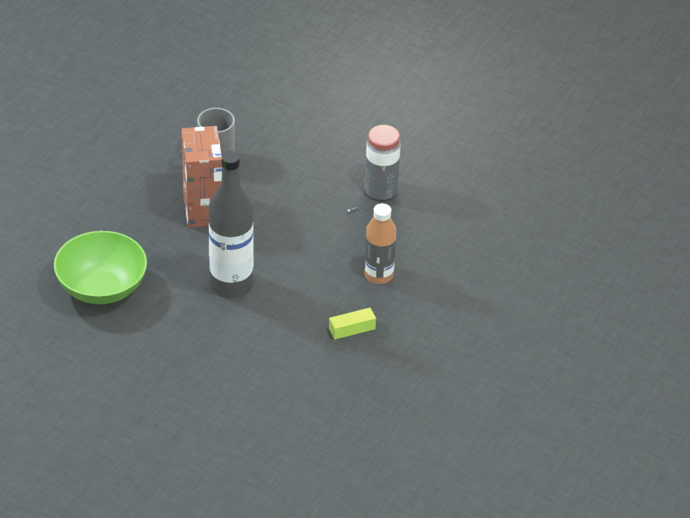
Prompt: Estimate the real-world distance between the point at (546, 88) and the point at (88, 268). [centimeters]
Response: Roughly 99 cm.

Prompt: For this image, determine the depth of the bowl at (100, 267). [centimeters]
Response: Roughly 432 cm.

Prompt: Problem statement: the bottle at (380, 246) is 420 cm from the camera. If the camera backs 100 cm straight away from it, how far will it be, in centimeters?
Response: 520 cm.

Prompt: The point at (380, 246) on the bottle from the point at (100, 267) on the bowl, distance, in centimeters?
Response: Roughly 49 cm.

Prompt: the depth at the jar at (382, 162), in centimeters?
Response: Roughly 434 cm.

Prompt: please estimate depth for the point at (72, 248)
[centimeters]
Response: Roughly 425 cm.

